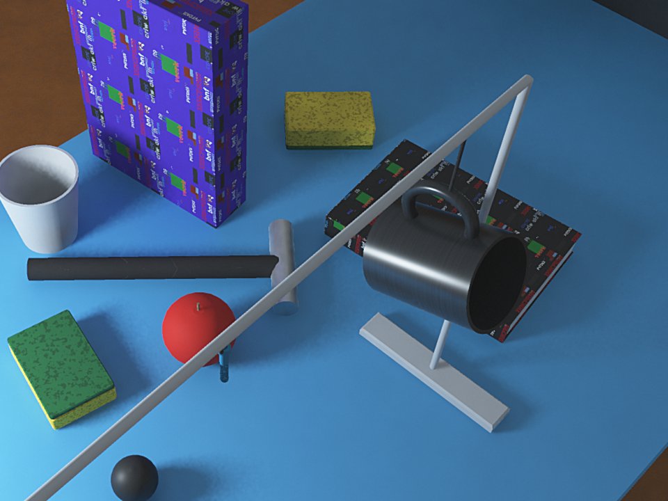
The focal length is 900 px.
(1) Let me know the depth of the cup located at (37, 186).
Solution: 1 m.
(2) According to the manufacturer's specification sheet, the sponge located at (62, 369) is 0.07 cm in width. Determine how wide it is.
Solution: I think there's been a mix-up: it looks like 0.07 m, not 0.07 cm.
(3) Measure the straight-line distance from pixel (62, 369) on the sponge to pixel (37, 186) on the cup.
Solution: 0.23 m.
